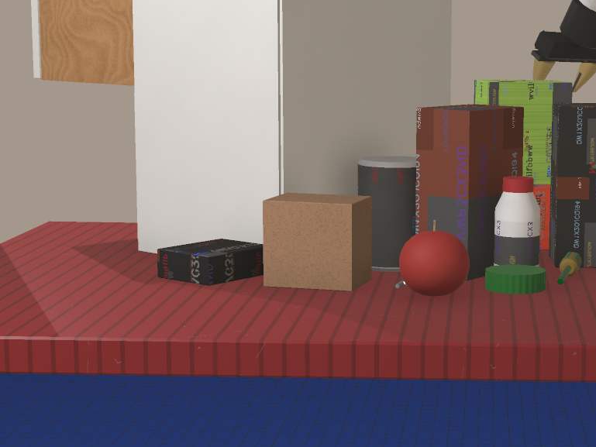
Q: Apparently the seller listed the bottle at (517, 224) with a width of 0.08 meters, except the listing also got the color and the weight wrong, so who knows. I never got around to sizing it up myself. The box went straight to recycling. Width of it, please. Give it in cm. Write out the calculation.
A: Distance ≈ 136.4 cm
Endpoints: (494, 220), (539, 221)
Size in the image = √((539 − 494)² + (221 − 220)²) = 45 px
Focal length ≈ 1410 px
Real size = distance × size in the image ÷ focal length = 136.4 × 45 ÷ 1410 = 4.4 cm
